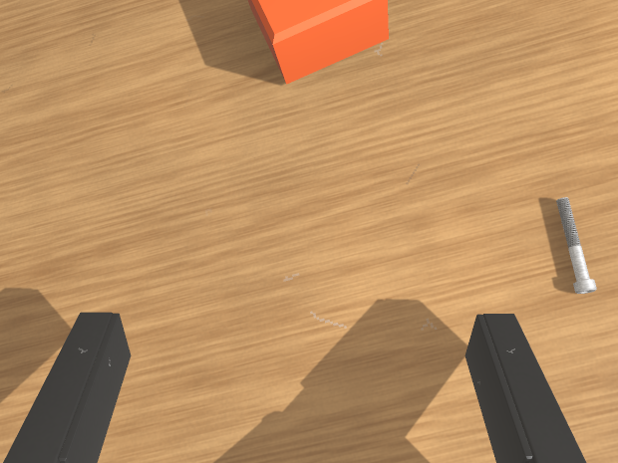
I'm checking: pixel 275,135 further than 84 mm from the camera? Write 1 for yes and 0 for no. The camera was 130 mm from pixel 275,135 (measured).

1

